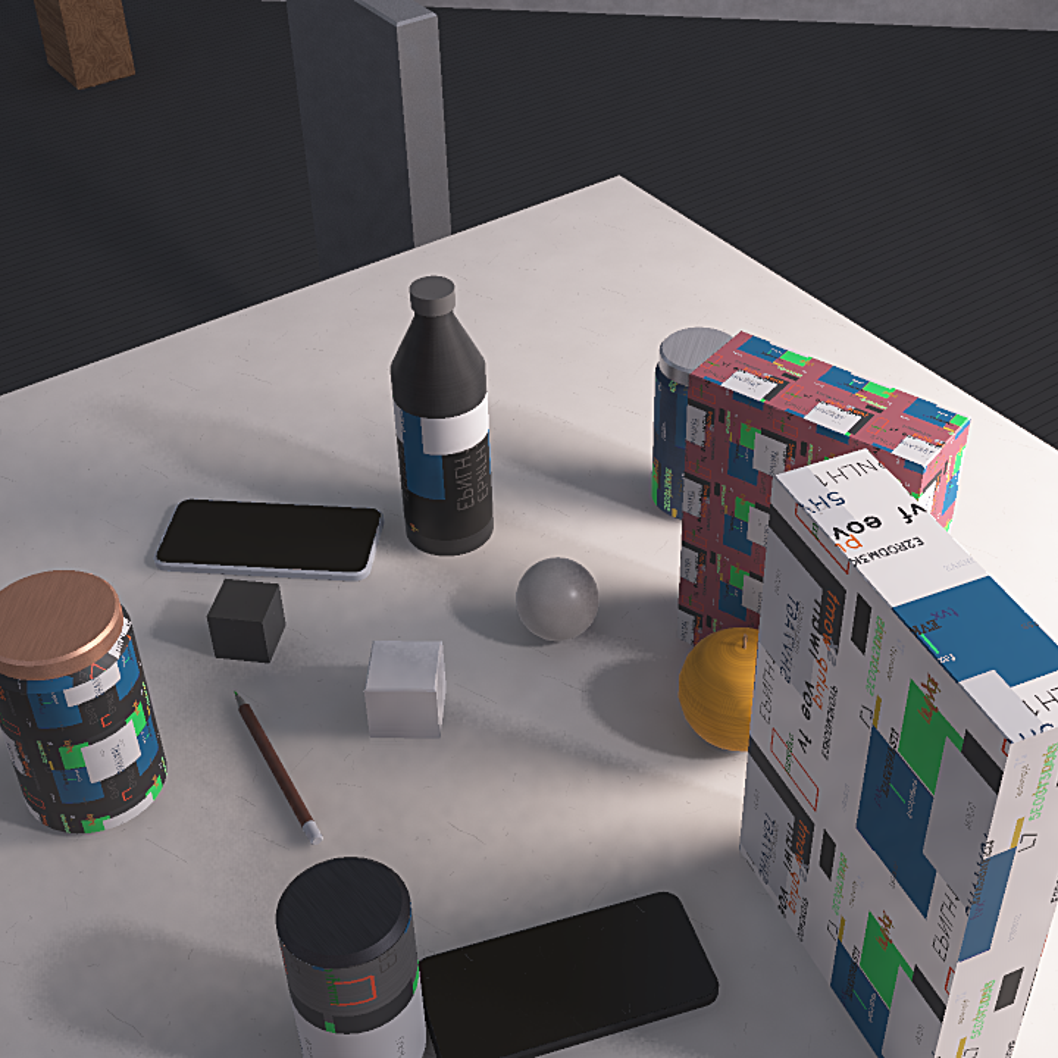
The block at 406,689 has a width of 5 centimetres.
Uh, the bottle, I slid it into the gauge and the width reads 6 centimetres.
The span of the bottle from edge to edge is 6 centimetres.
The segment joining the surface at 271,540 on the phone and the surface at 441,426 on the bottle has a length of 16 centimetres.
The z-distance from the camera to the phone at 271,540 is 113 centimetres.
